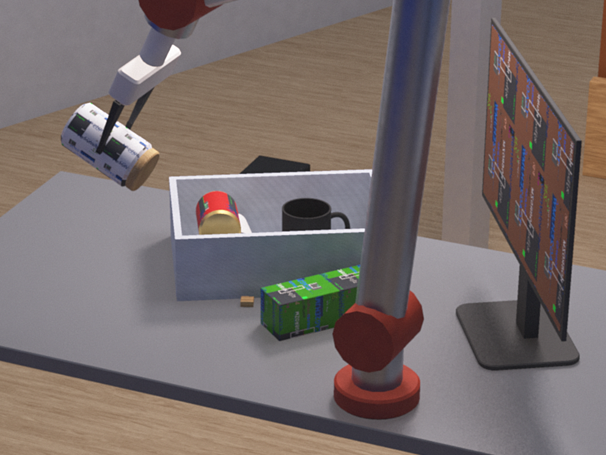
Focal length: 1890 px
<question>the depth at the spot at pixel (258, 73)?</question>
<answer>Approx. 6.89 metres.</answer>
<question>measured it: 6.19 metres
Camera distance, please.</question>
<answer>6.19 metres.</answer>
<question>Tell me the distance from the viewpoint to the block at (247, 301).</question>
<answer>Approx. 2.93 metres.</answer>
